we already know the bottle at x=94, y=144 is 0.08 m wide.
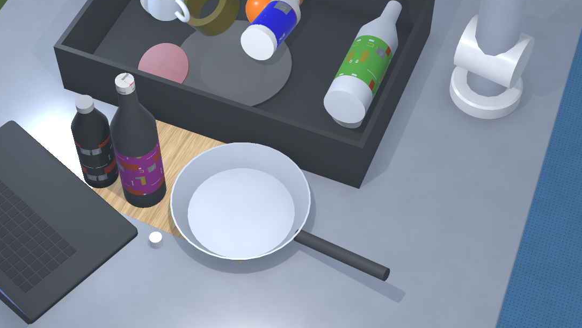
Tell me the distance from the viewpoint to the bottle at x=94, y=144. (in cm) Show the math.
Actual size = 8.0 cm (given)
Endpoints: (75, 146), (111, 137)
Size in the image = sqrt((111 - 75)^2 + (146 - 137)^2) = 37 px
Focal length ≈ 1070 px
Distance = focal length * actual size / size in the image = 1070 * 8.0 / 37 = 231.4 cm
